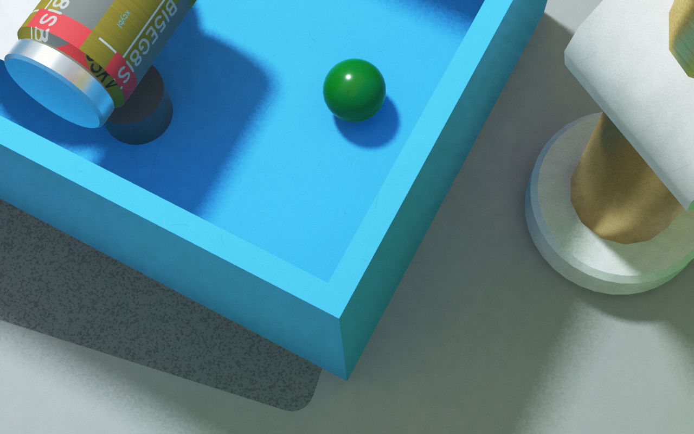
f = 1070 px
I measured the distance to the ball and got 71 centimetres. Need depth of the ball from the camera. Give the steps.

Distance from the camera ≈ 71.0 cm (your figure)
So the depth is 71.0 cm.
